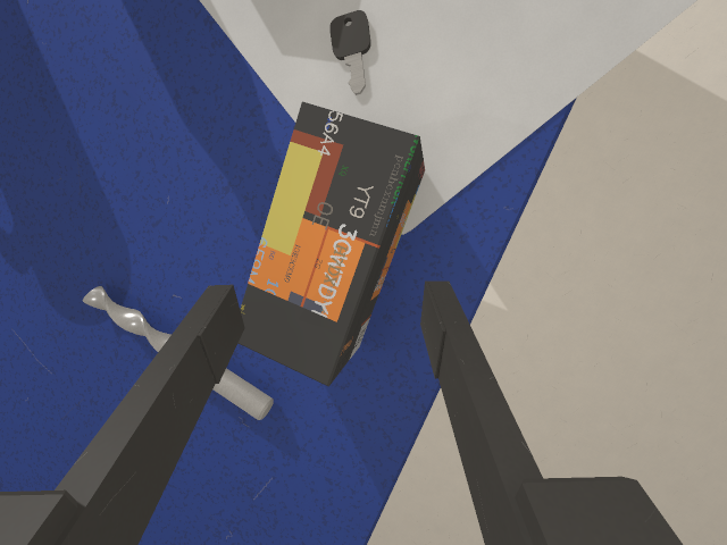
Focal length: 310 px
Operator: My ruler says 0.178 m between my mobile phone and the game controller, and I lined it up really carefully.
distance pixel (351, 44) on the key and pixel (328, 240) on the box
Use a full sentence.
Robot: Going straight from pixel (351, 44) on the key to pixel (328, 240) on the box covers 0.106 m.
